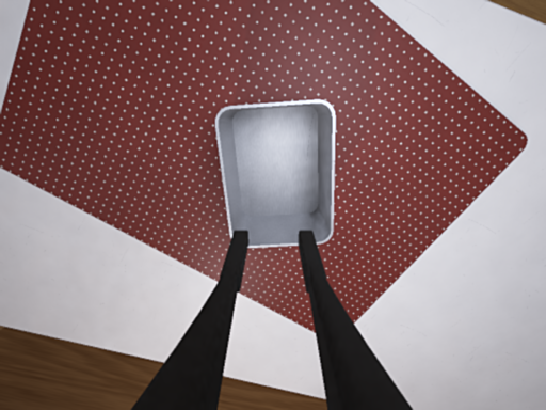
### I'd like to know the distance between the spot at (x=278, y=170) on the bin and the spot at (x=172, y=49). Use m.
0.159 m.

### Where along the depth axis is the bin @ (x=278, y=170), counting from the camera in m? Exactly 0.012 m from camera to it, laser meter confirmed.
Roughly 0.284 m. The 0.012 m figure must have the wrong number or unit.

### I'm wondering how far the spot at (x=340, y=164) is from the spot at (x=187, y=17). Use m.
0.21 m.

